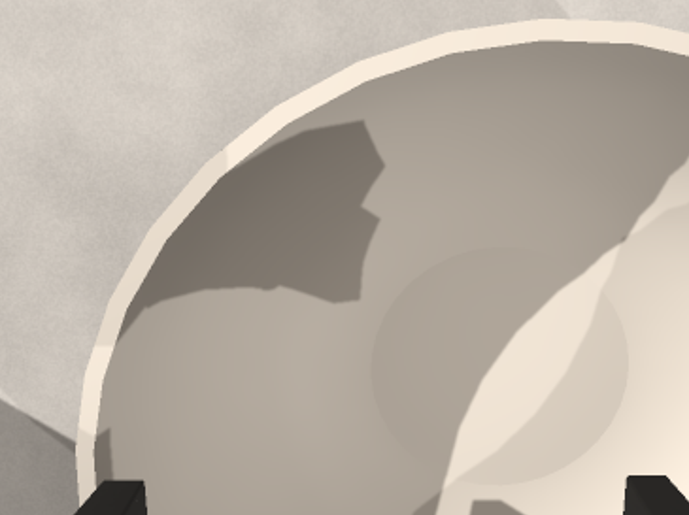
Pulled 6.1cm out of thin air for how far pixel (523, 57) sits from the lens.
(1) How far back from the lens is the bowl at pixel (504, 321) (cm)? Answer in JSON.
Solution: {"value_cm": 16.1}
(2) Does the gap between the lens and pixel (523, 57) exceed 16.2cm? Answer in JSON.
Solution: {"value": false}
